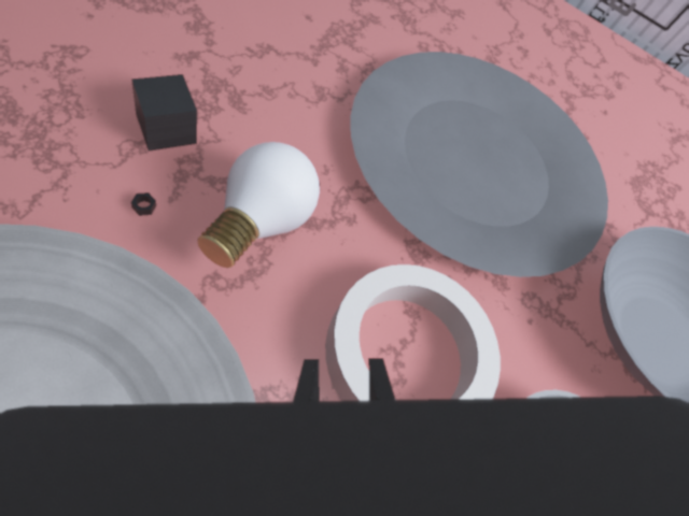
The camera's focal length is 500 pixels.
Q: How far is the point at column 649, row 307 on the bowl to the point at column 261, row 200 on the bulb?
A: Somewhere around 30.8 cm.
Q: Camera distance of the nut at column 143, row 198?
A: The depth is 31.9 cm.
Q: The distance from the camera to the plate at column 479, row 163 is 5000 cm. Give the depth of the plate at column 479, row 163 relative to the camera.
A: Roughly 41.4 cm. The 5000 cm figure must have the wrong number or unit.
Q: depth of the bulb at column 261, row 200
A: Depth: 29 cm.
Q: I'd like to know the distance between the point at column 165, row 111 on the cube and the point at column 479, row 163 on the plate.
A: Estimated: 24.4 cm.
